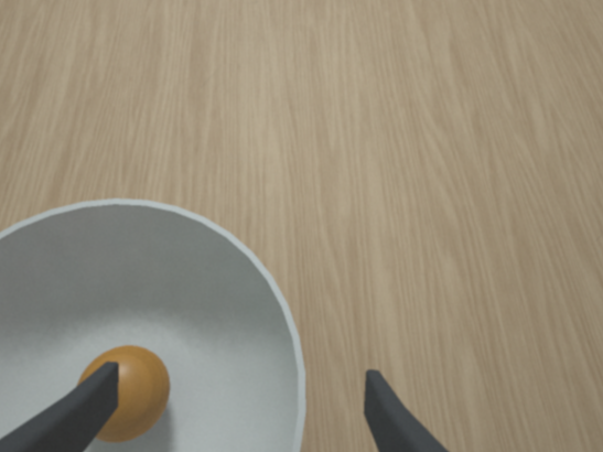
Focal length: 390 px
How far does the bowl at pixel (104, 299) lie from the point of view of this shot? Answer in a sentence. Relative to the camera, the bowl at pixel (104, 299) sits at a depth of 21 centimetres.
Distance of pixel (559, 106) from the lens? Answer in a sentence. Seen from the camera, pixel (559, 106) lies at a depth of 32 centimetres.
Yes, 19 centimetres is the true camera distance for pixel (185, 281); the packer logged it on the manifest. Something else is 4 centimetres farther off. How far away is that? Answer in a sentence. That would be 23 centimetres.
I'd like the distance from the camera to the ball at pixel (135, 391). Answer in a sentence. In camera coordinates, the ball at pixel (135, 391) has a depth of 15 centimetres.
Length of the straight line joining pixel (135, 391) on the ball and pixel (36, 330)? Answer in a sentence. The Euclidean distance from pixel (135, 391) on the ball to pixel (36, 330) measures 7 centimetres.
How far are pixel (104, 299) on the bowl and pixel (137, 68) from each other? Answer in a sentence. A string stretched from pixel (104, 299) on the bowl to pixel (137, 68) would measure 15 centimetres.
